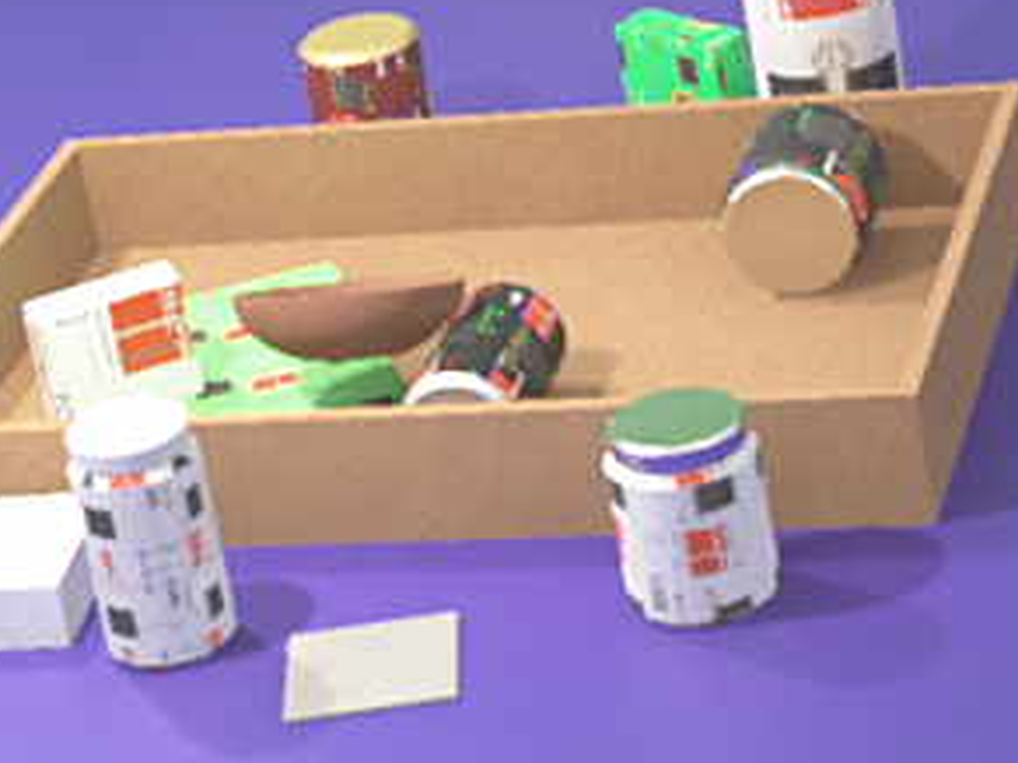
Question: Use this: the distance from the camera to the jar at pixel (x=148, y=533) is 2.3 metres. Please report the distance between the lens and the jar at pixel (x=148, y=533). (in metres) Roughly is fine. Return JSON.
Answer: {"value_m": 2.3}

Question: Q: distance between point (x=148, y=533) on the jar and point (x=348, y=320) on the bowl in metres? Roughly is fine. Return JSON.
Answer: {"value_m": 0.2}

